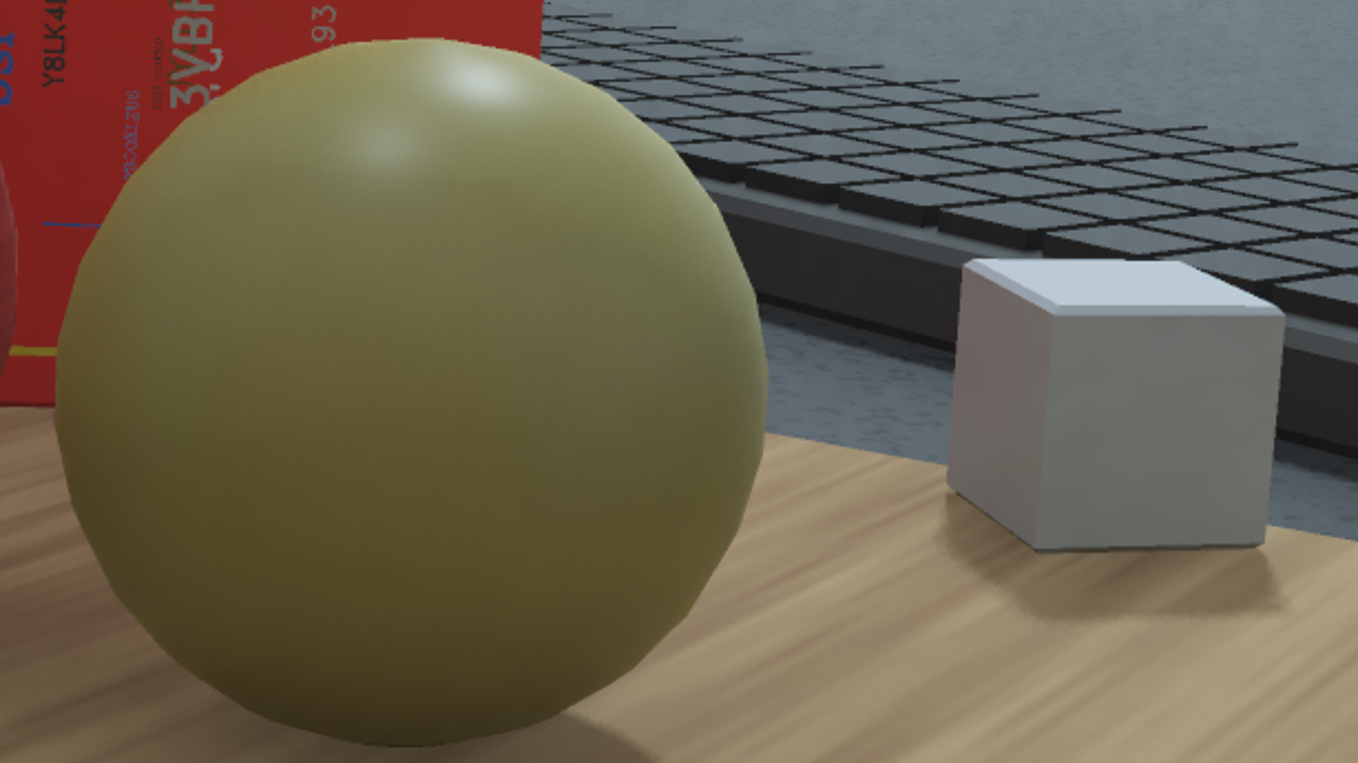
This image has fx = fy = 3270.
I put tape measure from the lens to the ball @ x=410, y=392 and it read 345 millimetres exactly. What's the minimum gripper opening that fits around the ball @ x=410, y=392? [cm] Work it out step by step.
Distance ≈ 34.5 cm (from the question)
Edges: (111, 212), (710, 571)
Size in the image = √((710 − 111)² + (571 − 212)²) = 698 px
True size = distance × size in the image / focal length = 34.5 × 698 / 3270 = 7.4 cm
